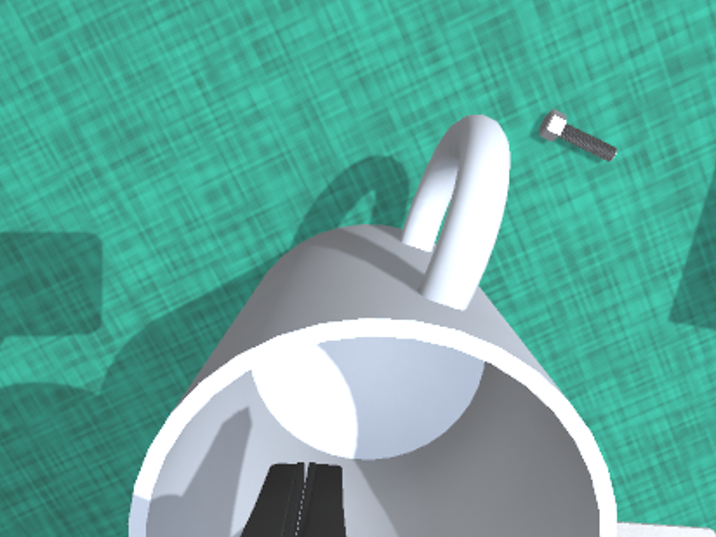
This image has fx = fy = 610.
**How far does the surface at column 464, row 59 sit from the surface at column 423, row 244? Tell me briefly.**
Straight line: 0.062 m.

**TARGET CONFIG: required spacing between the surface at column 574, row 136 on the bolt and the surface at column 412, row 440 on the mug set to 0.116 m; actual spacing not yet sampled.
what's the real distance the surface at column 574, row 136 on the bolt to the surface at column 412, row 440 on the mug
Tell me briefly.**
That's roughly 0.113 m.

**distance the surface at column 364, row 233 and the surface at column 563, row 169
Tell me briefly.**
roughly 0.069 m

